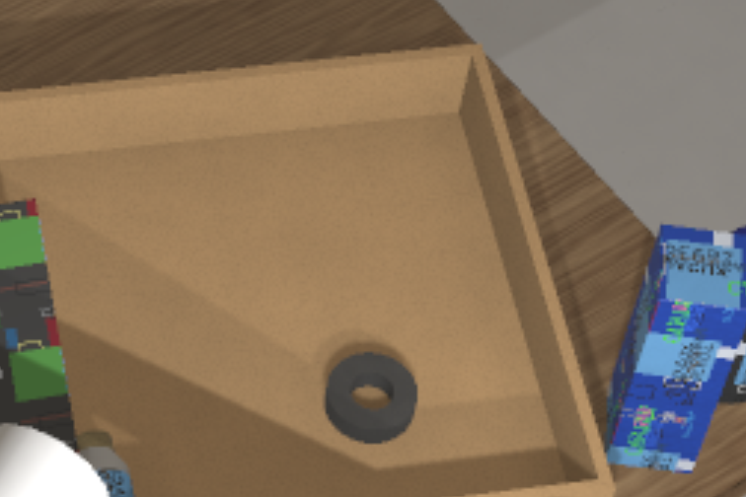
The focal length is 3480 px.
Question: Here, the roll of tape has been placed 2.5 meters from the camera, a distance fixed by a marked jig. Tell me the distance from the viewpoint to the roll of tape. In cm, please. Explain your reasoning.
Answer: Depth ~ 250.0 cm (from the question)
Answer: 250.0 cm
